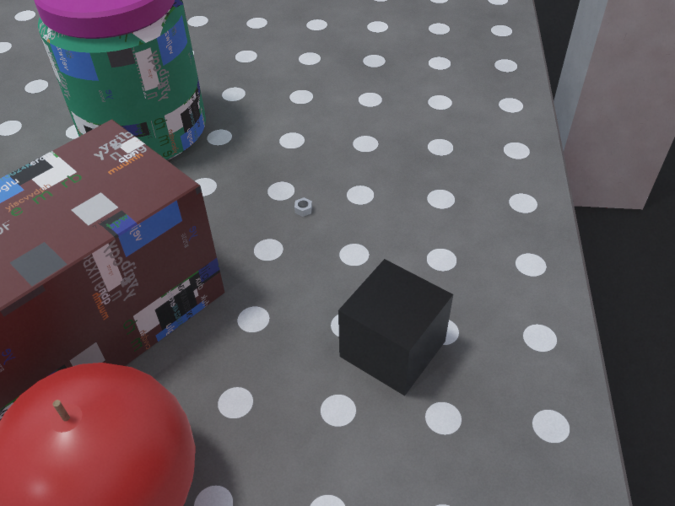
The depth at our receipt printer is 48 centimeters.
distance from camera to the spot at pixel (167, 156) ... 42.2 centimeters
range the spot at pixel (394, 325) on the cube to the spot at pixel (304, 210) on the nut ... 11.8 centimeters
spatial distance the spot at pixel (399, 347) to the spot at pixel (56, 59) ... 24.7 centimeters
